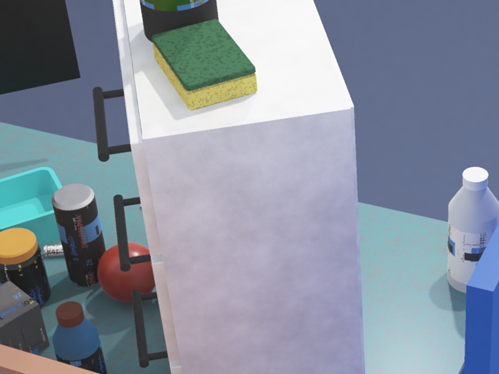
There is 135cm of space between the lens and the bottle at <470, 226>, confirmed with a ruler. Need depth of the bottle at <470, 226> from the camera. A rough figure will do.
135cm
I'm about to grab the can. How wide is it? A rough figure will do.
around 5cm
